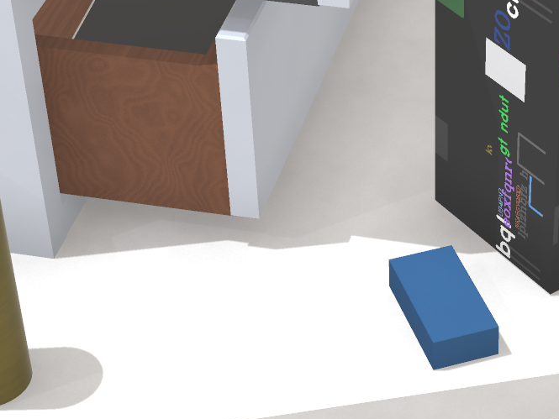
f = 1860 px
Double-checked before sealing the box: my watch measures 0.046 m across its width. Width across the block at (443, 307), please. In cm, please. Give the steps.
Depth ≈ 72.1 cm
Edges: (409, 324), (477, 289)
Size in the image = √((477 - 409)² + (324 - 289)²) = 76 px
Real size = depth × size in the image / focal length = 72.1 × 76 / 1860 = 2.9 cm
